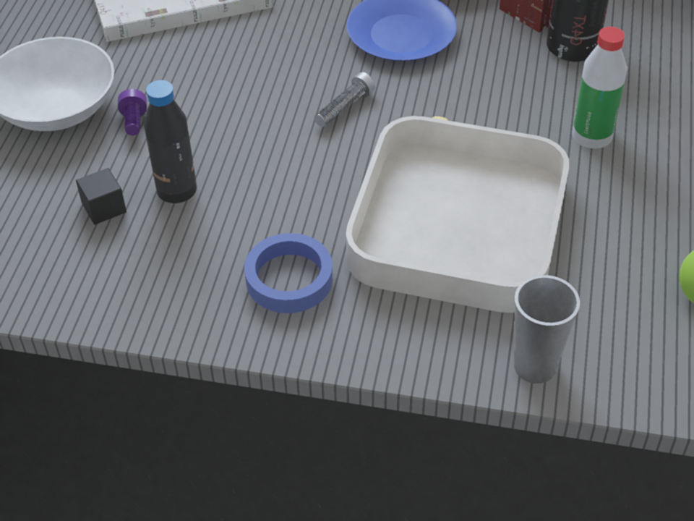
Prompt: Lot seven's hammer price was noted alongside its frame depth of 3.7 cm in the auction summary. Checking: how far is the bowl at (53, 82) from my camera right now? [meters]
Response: 1.591 m

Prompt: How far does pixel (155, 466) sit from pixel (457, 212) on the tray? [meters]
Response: 0.975 m

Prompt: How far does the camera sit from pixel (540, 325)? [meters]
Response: 1.175 m

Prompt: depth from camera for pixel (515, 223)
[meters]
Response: 1.413 m

